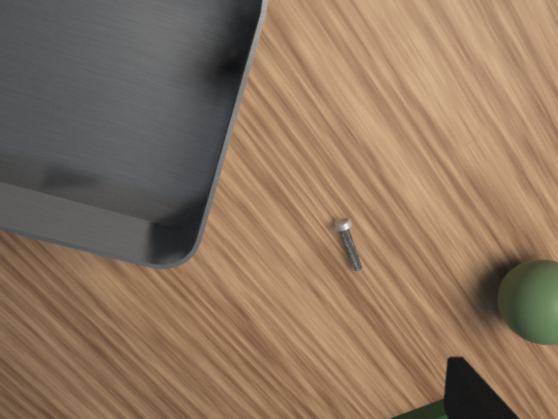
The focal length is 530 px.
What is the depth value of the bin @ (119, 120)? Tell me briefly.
Close to 32.6 centimetres.
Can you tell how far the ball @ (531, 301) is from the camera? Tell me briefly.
It's 33.5 centimetres away.
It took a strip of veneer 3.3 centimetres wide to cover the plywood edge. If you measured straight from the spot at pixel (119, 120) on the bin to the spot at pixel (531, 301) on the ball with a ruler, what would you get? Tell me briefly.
Approximately 28.2 centimetres.
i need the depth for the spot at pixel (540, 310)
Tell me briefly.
33.2 centimetres.
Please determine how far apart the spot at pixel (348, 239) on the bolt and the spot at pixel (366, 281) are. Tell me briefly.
About 4 centimetres.
